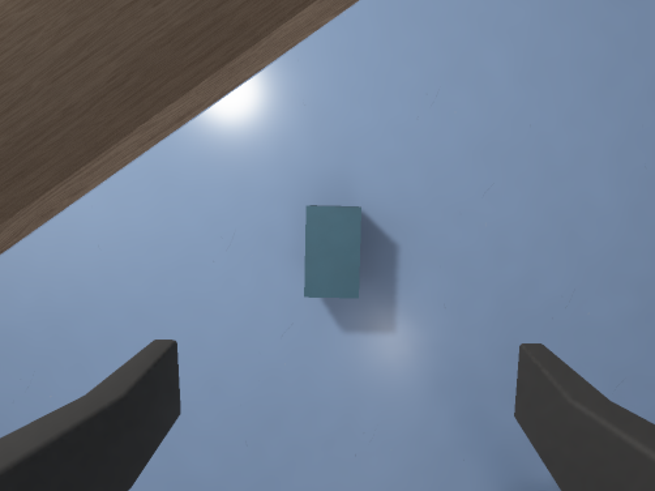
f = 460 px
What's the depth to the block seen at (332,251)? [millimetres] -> 403
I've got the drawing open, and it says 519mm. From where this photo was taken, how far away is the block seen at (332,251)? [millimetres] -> 519
